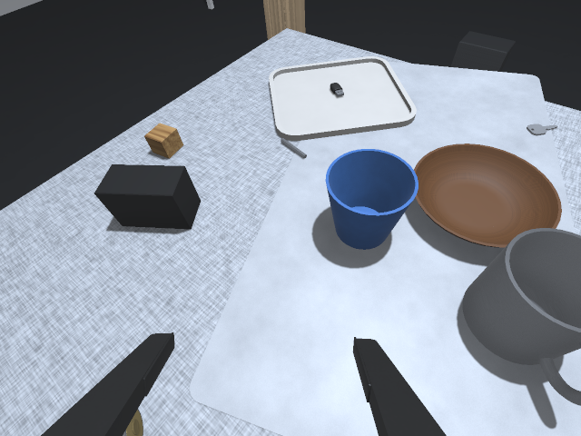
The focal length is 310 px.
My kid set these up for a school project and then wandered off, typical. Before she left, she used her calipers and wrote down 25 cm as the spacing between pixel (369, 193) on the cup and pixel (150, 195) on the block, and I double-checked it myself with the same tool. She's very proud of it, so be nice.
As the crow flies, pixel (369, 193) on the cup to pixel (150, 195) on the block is 25 cm.
